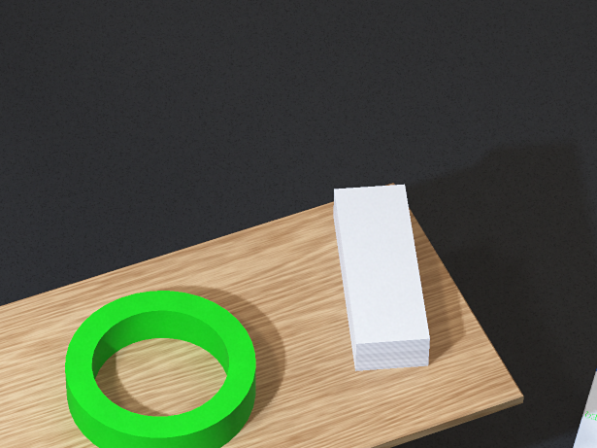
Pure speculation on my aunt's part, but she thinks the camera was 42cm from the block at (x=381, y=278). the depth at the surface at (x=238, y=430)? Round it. Depth: 188cm.
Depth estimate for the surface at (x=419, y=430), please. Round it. The depth is 189cm.
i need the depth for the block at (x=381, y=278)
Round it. Approximately 193cm.
